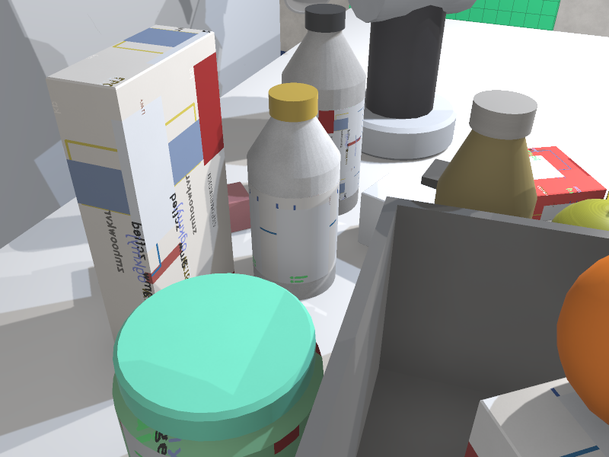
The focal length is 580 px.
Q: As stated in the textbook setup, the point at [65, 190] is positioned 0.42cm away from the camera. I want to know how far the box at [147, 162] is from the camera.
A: 27.3cm
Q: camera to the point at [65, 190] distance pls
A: Roughly 70.7cm. The 0.42cm figure must have the wrong number or unit.
